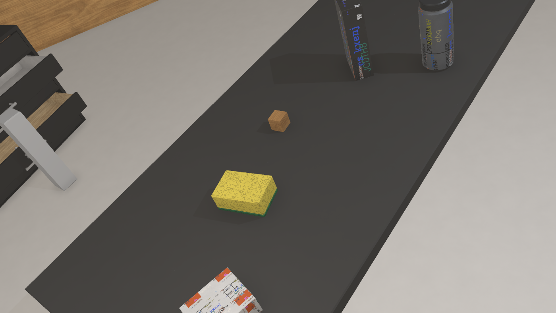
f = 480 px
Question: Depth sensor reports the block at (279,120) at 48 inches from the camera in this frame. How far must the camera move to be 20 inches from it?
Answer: 28 inches

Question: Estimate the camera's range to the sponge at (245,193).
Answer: about 41.4 inches

